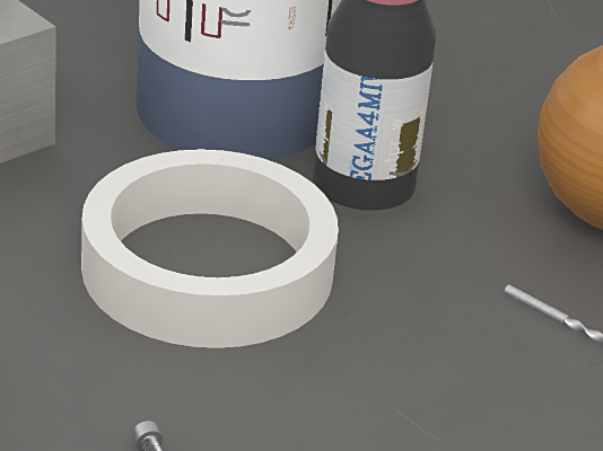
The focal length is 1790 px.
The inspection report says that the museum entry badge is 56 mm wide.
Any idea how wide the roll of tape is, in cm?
9.5 cm

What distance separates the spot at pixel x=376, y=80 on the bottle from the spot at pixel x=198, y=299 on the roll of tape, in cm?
12.2 cm

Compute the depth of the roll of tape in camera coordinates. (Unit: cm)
64.2 cm

